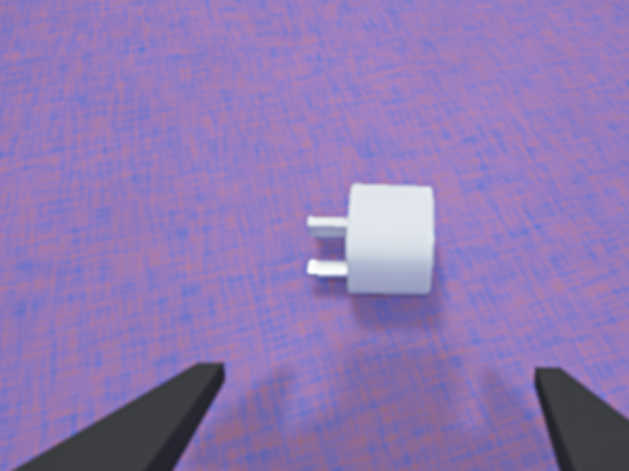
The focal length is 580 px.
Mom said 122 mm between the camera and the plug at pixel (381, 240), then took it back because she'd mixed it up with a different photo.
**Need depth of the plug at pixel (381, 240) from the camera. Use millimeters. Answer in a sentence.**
Measured from the camera, the plug at pixel (381, 240) is 239 mm away.

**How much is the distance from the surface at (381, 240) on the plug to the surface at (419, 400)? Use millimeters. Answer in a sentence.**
Going straight from the surface at (381, 240) on the plug to the surface at (419, 400) covers 68 mm.

